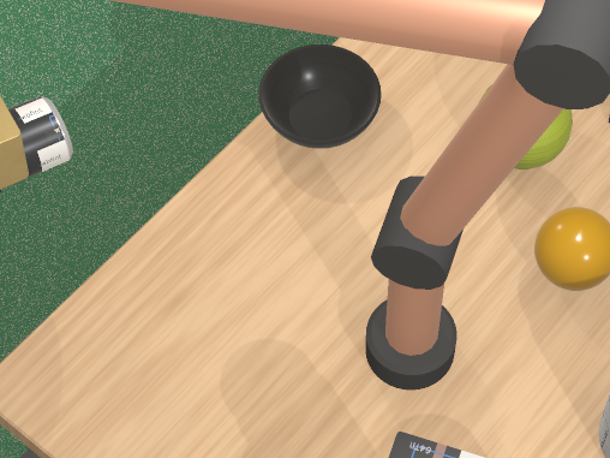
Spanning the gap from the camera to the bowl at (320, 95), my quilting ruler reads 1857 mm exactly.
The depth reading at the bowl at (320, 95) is 1857 mm.
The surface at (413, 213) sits 1407 mm from the camera.
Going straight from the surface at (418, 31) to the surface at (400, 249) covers 306 mm.
